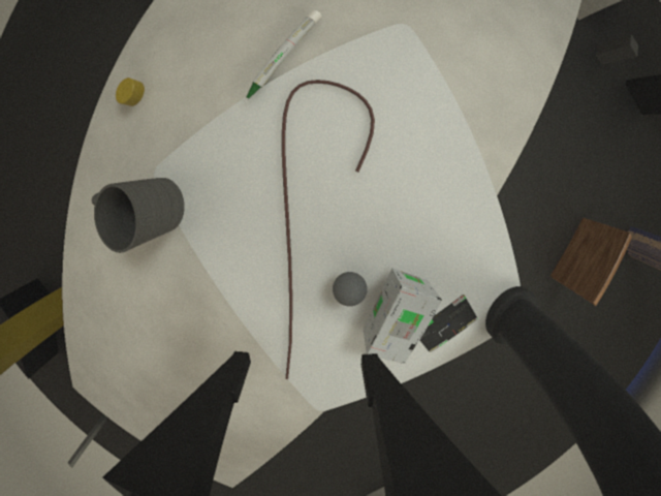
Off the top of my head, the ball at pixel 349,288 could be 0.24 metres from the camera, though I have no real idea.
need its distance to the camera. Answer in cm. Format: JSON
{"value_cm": 28.3}
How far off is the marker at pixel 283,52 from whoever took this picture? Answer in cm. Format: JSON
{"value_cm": 23.6}
